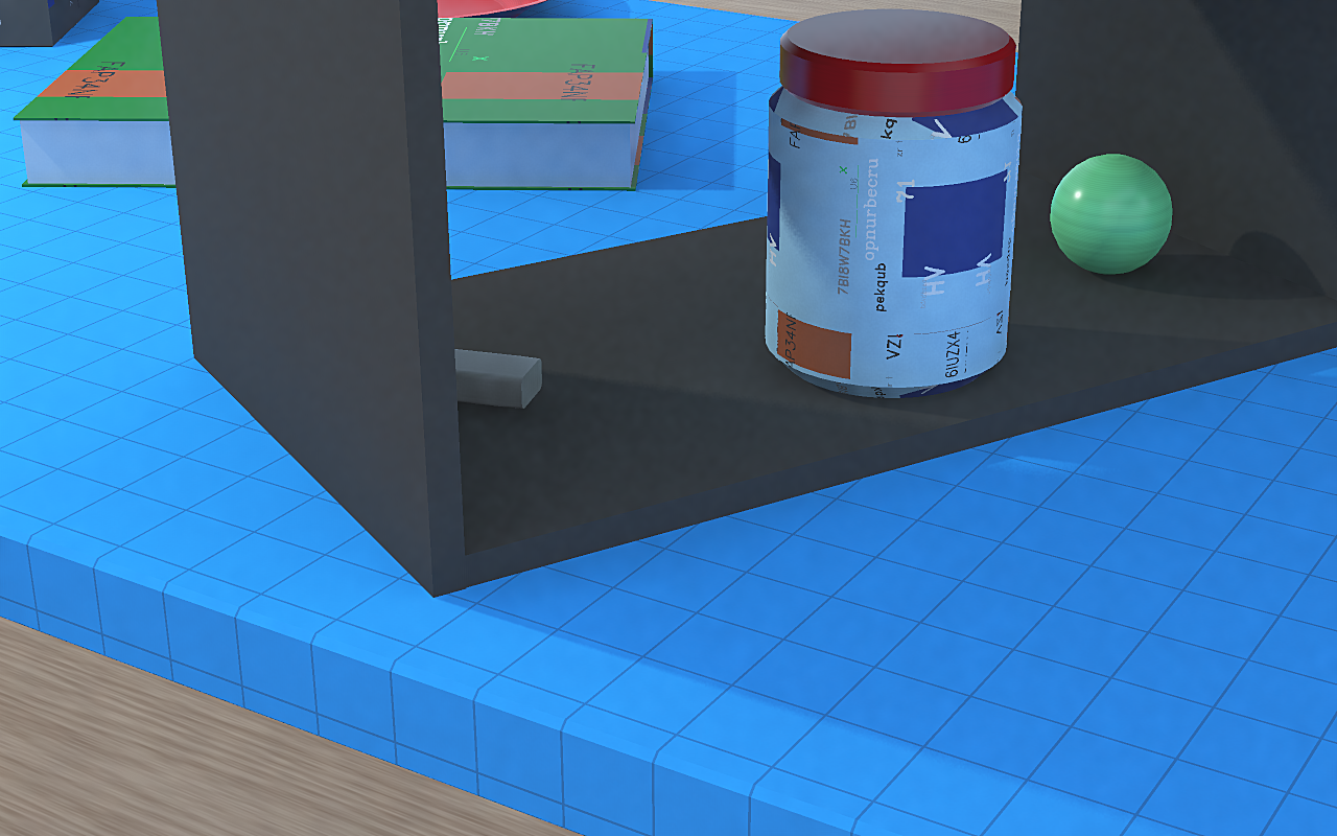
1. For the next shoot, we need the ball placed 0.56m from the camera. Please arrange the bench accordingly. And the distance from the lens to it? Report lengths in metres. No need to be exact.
0.68
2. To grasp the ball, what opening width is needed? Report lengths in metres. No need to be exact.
0.04
